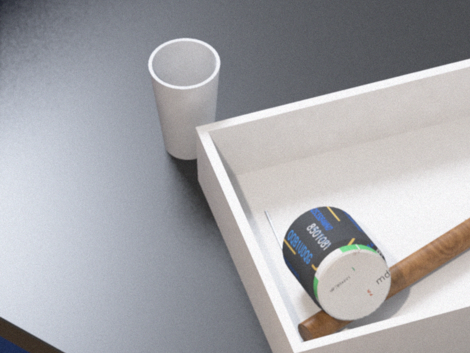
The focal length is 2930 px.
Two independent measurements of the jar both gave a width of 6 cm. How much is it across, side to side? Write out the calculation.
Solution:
Physical size ≈ 6.0 cm (from the question)
No estimate is needed, so the answer is 6.0 cm.
